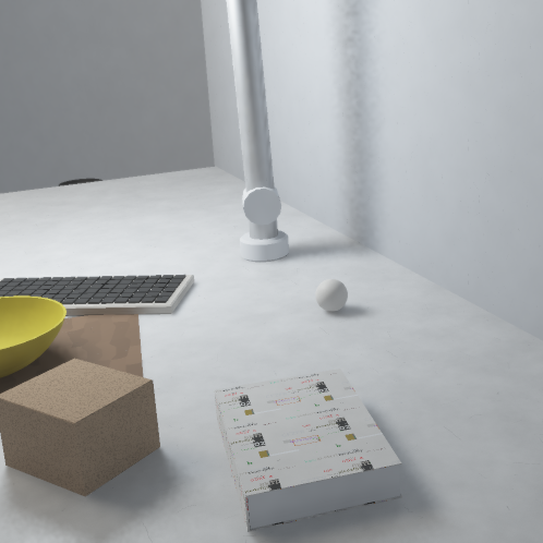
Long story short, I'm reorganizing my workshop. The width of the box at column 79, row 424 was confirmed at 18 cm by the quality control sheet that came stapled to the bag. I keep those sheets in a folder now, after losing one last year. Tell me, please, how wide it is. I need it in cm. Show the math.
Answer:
Physical span ≈ 18.0 cm (as stated)
No estimate is needed, so the answer is 18.0 cm.
